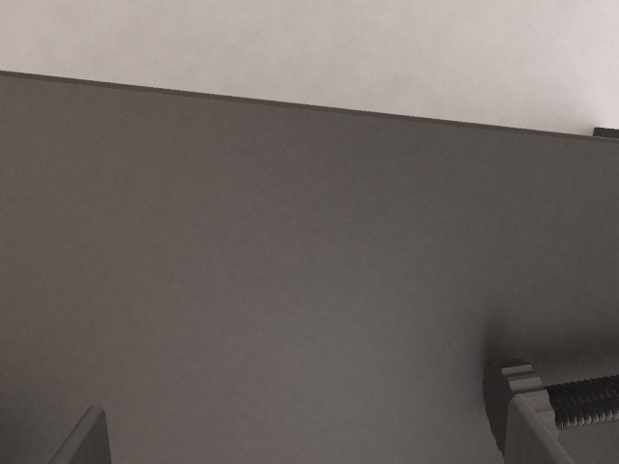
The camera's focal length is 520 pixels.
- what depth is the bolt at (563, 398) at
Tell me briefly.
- Close to 23 centimeters.
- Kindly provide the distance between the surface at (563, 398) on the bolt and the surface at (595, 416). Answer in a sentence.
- It's about 1.6 centimeters.
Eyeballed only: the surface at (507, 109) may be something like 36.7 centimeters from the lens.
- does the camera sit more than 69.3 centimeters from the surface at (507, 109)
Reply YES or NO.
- YES
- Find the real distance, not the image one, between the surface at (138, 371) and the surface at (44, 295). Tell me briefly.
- Straight line: 5.5 centimeters.
